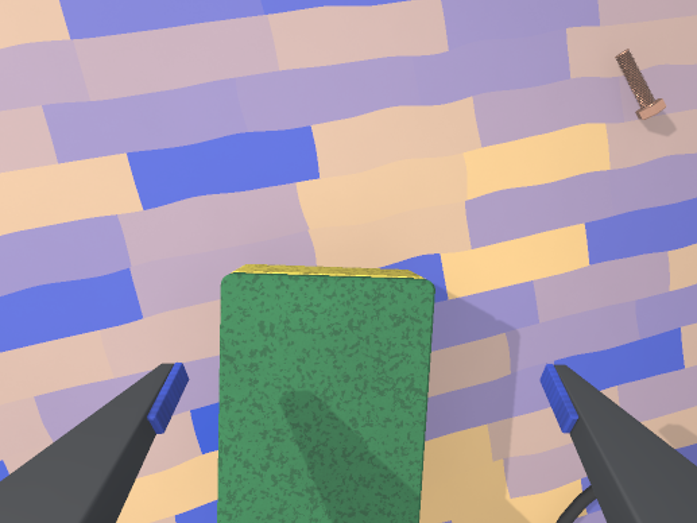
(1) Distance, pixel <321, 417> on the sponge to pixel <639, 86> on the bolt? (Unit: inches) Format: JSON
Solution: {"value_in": 7.3}
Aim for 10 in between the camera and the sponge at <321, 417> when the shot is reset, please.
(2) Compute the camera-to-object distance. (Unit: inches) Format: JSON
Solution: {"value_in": 5.1}
